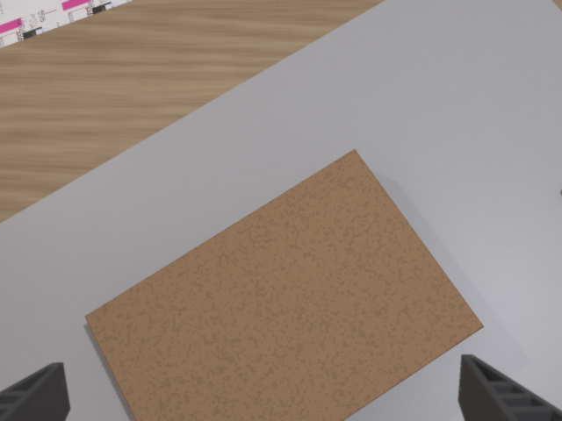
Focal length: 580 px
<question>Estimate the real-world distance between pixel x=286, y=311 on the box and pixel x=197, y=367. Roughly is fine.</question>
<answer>6 centimetres</answer>
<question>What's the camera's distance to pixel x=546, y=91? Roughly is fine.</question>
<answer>37 centimetres</answer>
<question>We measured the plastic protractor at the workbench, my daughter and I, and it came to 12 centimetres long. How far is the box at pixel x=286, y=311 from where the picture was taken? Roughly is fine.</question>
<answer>32 centimetres</answer>
